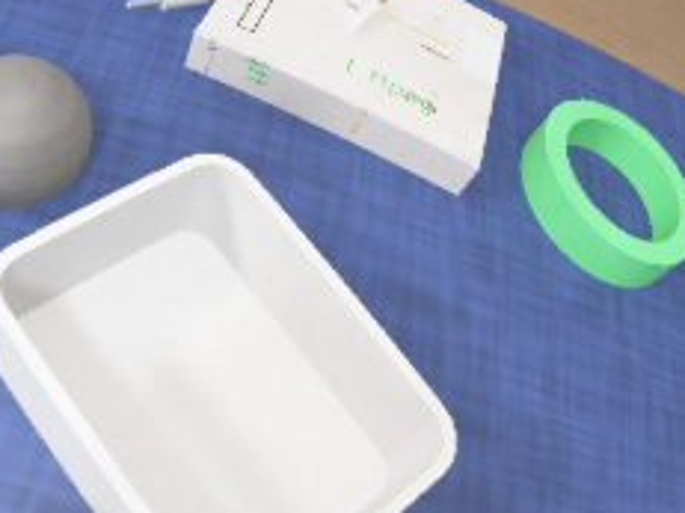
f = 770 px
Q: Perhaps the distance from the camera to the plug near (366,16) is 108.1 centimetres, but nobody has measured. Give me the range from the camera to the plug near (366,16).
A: It's 36 centimetres away.
